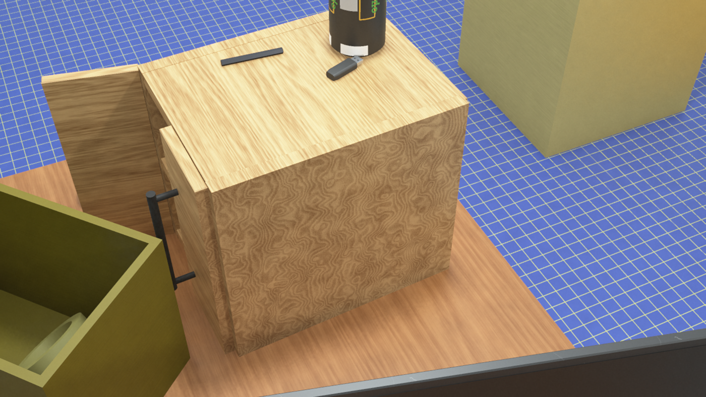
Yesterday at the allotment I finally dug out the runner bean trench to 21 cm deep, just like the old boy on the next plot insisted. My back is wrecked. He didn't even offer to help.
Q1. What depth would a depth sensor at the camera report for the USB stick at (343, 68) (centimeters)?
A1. Roughly 98.6 cm from the viewpoint.

